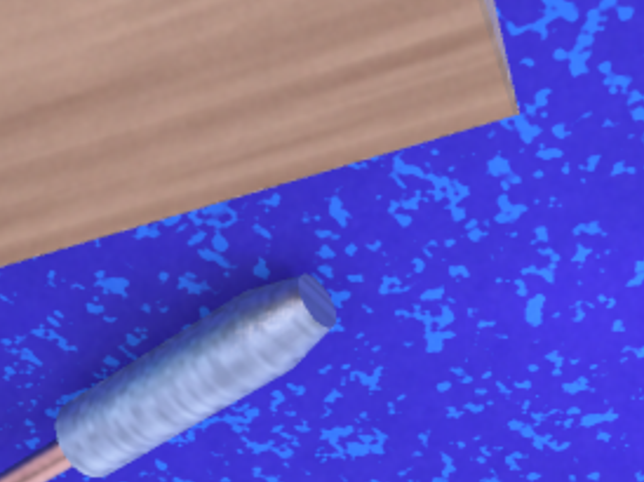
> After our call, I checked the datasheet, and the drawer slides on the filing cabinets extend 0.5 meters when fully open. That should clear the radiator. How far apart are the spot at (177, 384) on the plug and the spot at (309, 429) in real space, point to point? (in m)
0.024 meters.
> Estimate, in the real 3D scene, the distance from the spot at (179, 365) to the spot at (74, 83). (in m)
0.052 meters.
